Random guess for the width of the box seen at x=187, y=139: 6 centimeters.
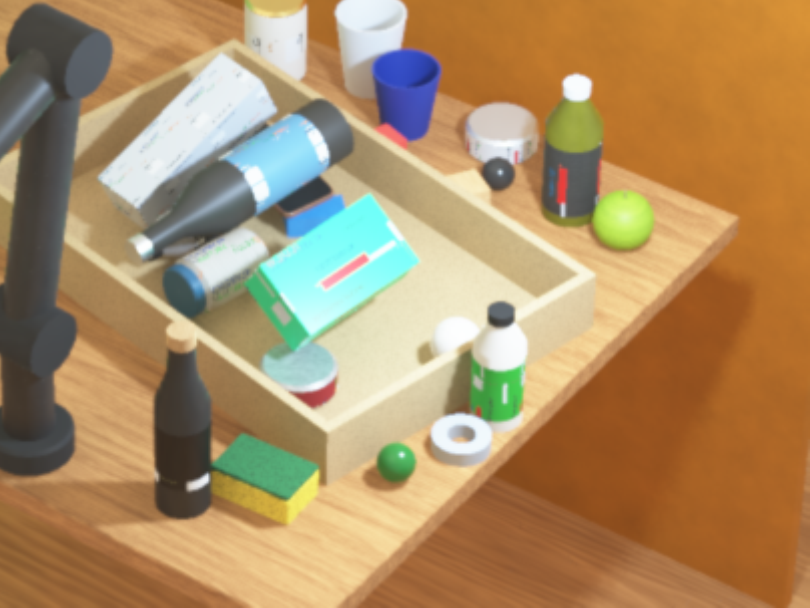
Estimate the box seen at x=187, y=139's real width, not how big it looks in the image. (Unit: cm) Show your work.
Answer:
Distance ≈ 459.4 cm
Opposite edges: (160, 117), (208, 165)
Apparent span = √((208 - 160)² + (165 - 117)²) = 68 px
Focal length ≈ 4030 px
Physical span = distance × apparent span / focal length = 459.4 × 68 / 4030 = 7.8 cm
